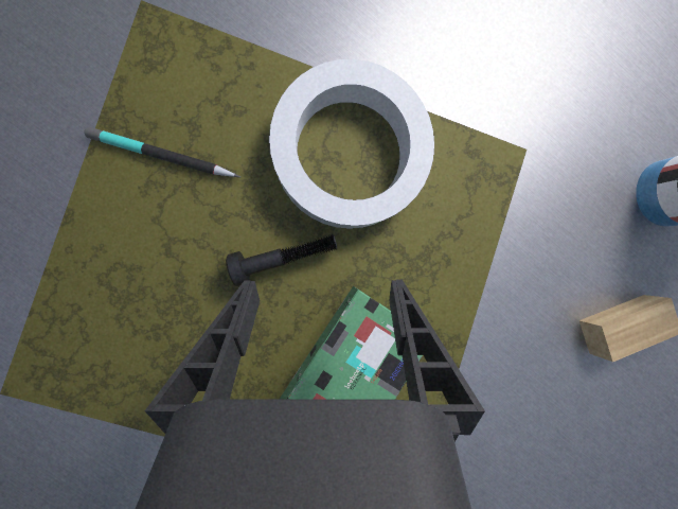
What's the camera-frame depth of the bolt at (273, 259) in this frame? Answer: About 20.5 cm
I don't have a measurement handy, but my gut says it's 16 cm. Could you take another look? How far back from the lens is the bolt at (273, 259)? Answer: About 20.5 cm
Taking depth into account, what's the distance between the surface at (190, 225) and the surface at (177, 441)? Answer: About 16.9 cm
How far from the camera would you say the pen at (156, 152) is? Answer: About 20.7 cm
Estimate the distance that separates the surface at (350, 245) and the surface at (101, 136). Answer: About 18 cm
